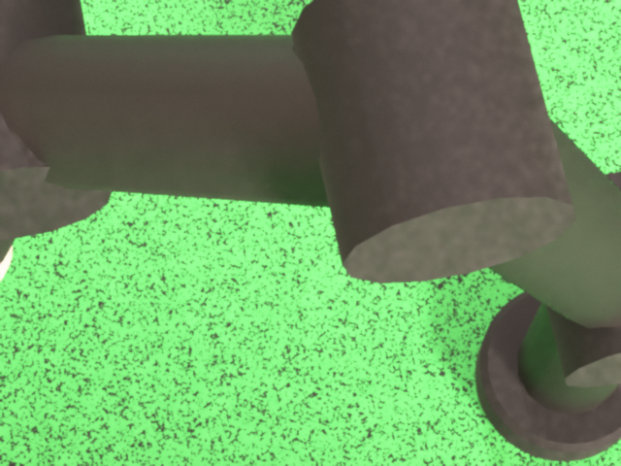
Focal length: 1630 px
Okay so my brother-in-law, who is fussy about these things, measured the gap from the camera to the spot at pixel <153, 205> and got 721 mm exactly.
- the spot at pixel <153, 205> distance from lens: 721 mm
